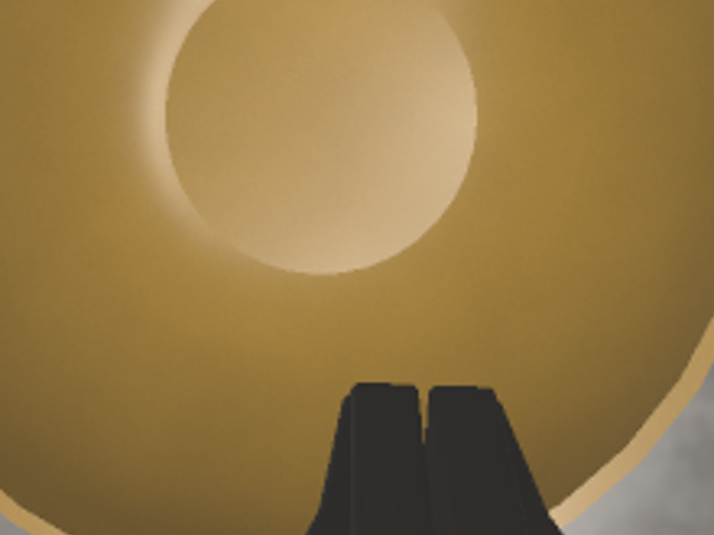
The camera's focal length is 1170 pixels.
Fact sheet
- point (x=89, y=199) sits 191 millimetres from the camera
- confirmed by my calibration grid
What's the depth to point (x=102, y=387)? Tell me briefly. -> Depth: 182 millimetres.
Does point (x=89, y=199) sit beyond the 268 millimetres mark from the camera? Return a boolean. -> False
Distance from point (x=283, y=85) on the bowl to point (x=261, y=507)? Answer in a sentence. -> It comes to 66 millimetres.
